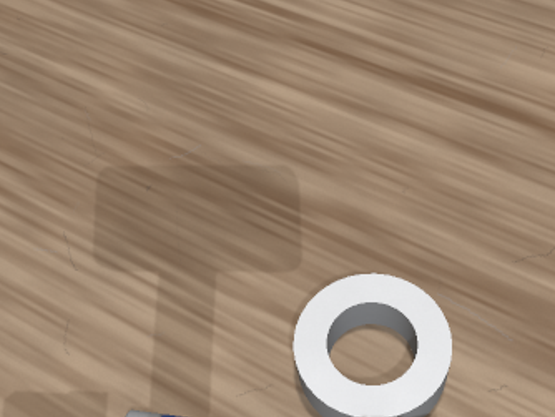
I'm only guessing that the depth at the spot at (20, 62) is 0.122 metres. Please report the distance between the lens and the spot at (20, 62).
approx. 0.399 metres
